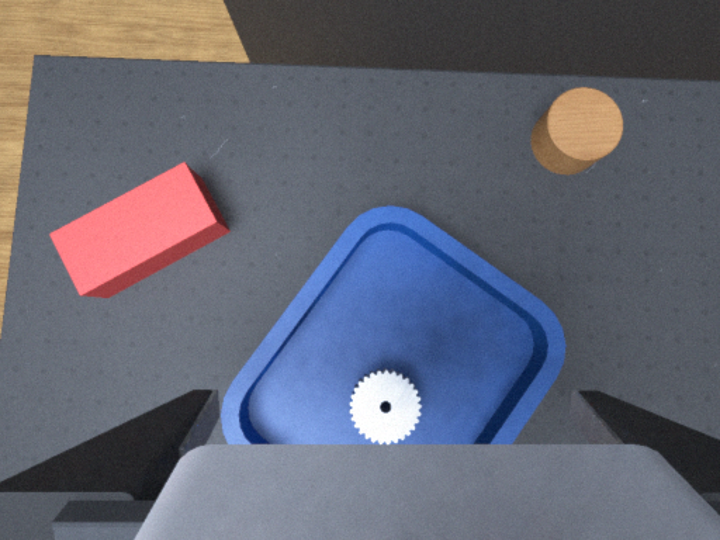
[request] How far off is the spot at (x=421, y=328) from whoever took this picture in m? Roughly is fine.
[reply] 0.22 meters
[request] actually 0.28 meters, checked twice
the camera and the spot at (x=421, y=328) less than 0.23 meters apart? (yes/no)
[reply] no
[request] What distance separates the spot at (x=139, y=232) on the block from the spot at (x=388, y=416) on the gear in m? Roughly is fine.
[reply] 0.16 meters
